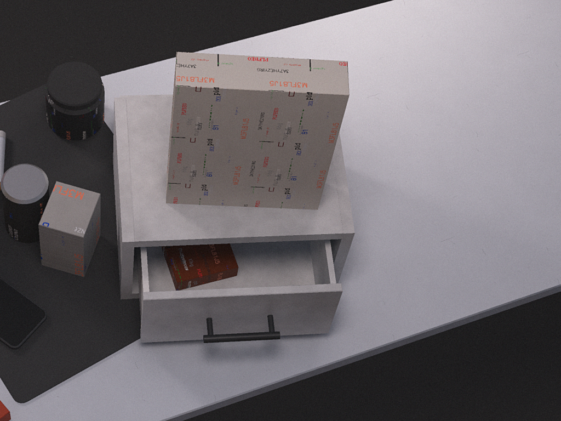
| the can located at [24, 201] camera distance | 1.88 m |
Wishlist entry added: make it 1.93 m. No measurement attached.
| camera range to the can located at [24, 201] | 1.88 m |
